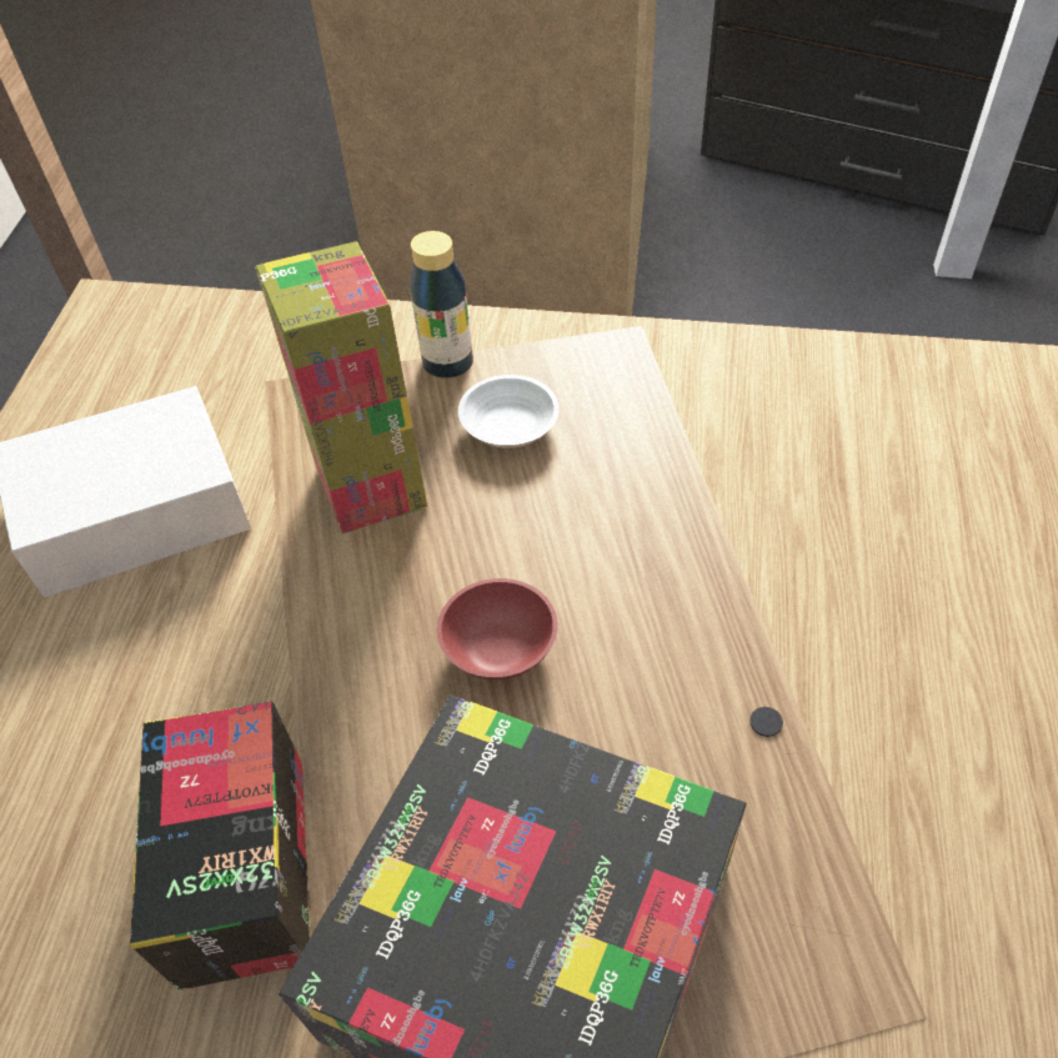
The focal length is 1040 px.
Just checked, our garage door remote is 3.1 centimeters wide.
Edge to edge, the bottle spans 4.2 centimeters.
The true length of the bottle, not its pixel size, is 11.5 centimeters.
